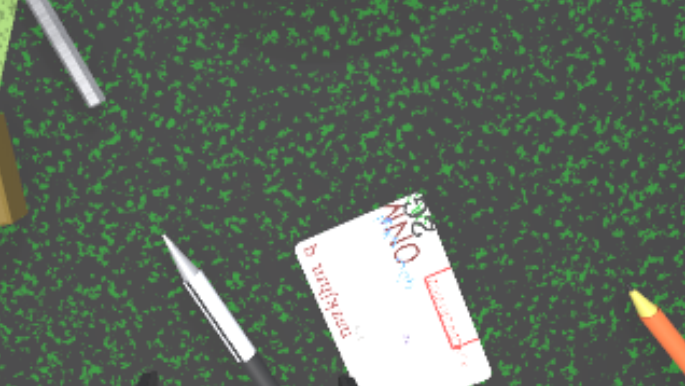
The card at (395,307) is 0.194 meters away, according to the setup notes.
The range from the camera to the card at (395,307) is 0.194 meters.
